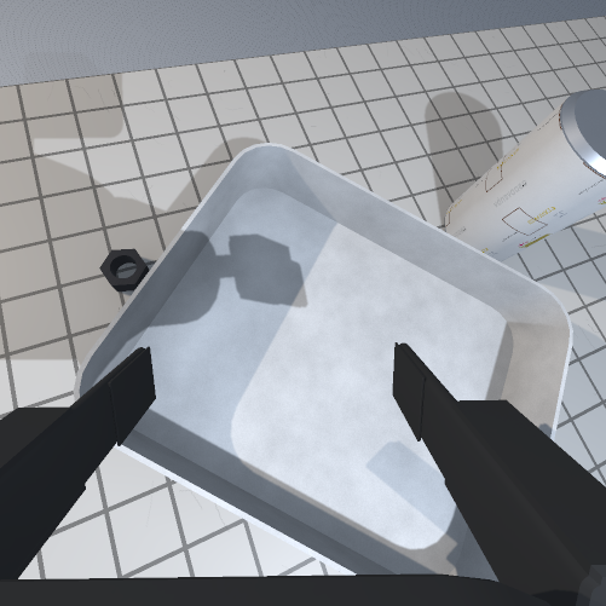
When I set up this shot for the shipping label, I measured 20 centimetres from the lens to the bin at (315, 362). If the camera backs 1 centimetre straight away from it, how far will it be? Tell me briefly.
That would be 21 centimetres.

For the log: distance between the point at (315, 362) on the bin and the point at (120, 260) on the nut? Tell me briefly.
It comes to 12.5 centimetres.

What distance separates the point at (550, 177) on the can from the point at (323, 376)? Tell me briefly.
It comes to 15.2 centimetres.

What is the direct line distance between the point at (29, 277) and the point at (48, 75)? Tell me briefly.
113.5 centimetres

